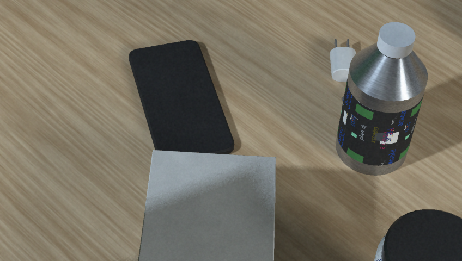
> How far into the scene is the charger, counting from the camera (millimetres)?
About 946 mm
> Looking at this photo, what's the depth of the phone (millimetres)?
About 920 mm
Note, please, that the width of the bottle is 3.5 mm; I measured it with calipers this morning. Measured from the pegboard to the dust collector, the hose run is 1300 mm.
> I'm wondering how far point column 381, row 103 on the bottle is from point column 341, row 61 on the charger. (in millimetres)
About 151 mm
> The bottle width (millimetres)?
I think there's been a mix-up: it looks like 66 mm, not 3.5 mm.
